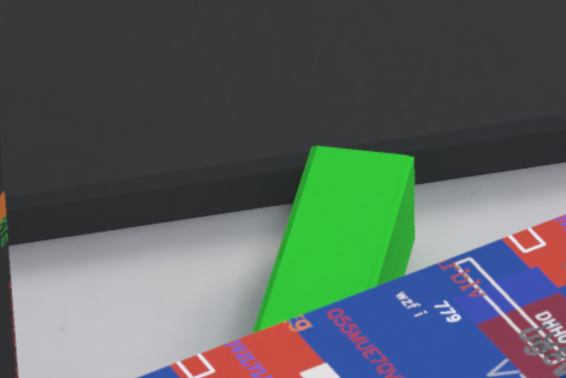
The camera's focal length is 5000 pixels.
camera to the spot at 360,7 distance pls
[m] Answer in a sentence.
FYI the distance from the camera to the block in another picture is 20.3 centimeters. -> The distance from the camera to the spot at 360,7 is 0.998 m.
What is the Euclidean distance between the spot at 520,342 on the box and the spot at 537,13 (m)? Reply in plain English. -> Straight-line distance, the spot at 520,342 on the box to the spot at 537,13: 0.147 m.
